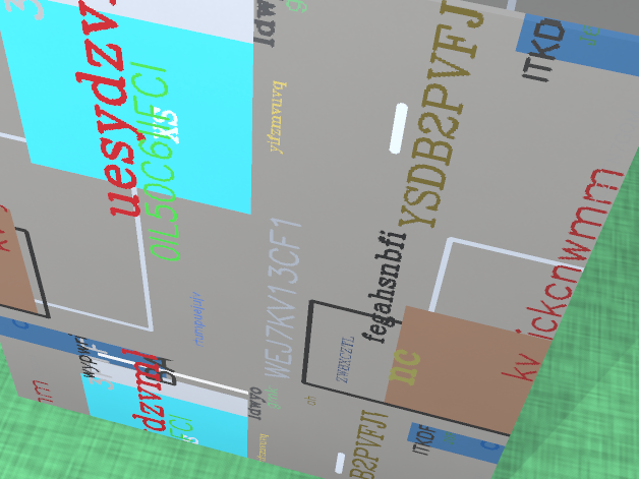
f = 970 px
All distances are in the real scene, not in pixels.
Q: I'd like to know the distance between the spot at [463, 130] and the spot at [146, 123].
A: Approx. 7.2 centimetres.
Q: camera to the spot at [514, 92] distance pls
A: Approx. 18.7 centimetres.
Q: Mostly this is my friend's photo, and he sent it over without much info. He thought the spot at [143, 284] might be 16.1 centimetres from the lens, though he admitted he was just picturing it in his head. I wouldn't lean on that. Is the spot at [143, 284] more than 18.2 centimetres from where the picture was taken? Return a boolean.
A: True
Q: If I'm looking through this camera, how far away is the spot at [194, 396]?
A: Approx. 30.5 centimetres.
